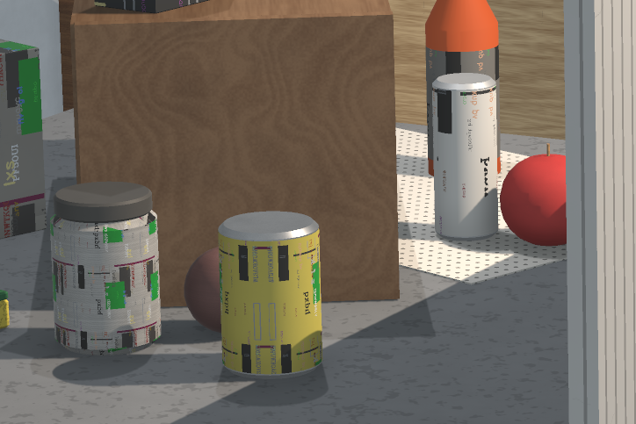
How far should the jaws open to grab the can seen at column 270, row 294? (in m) ~0.07 metres
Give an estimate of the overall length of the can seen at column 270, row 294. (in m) ~0.12 metres
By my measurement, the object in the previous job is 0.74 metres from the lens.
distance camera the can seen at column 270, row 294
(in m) ~2.59 metres
